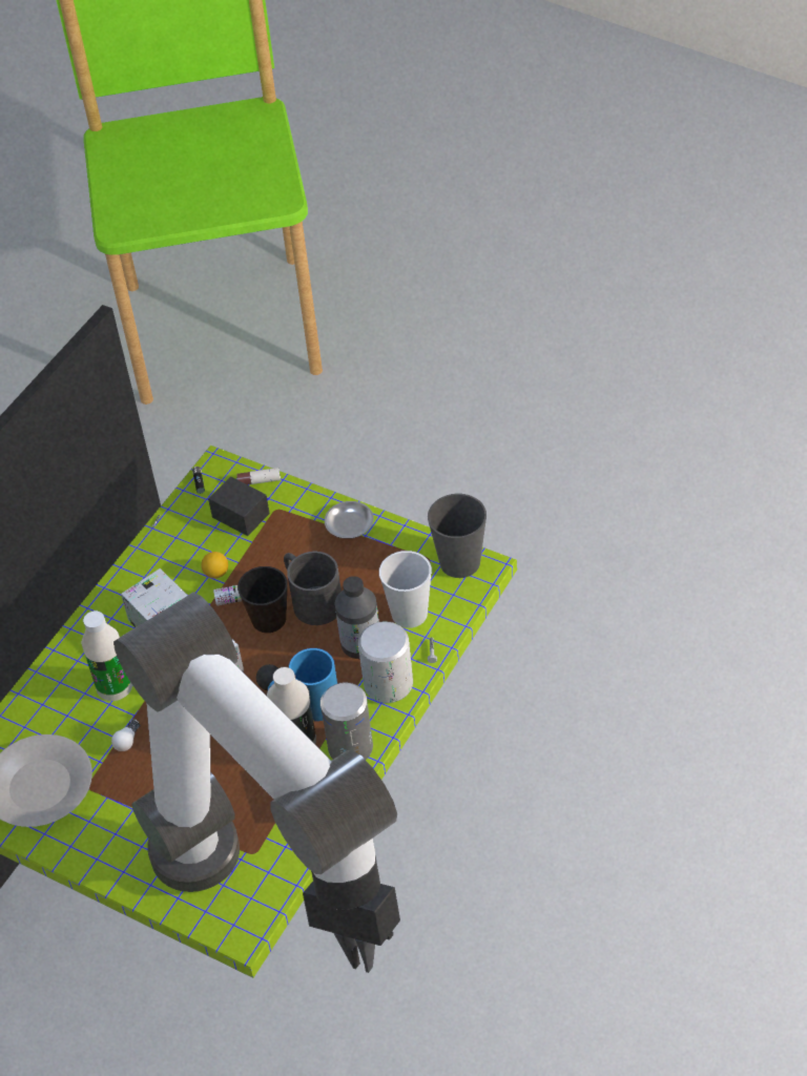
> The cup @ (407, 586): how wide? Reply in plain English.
Roughly 0.07 m.
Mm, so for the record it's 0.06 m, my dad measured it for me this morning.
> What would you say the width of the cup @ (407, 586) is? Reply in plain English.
0.06 m
